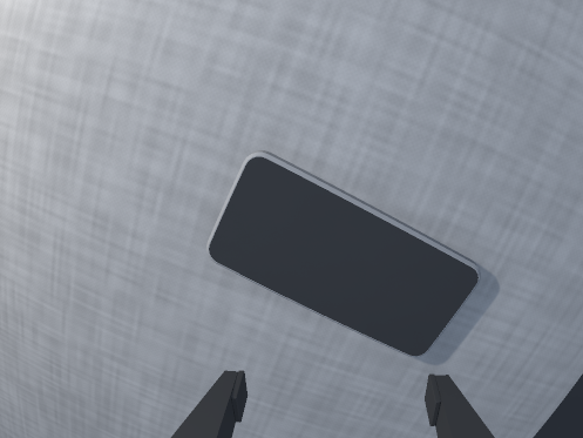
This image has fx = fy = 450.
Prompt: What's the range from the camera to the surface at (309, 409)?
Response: 0.278m

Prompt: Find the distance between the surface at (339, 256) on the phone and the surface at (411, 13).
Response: 0.128m

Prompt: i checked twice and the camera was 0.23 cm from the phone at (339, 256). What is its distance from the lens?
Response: Roughly 0.23m. The 0.23 cm figure must have the wrong number or unit.

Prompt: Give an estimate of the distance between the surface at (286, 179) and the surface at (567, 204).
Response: 0.153m

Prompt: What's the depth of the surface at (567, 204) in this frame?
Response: 0.211m

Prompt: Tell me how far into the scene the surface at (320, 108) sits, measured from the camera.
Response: 0.215m

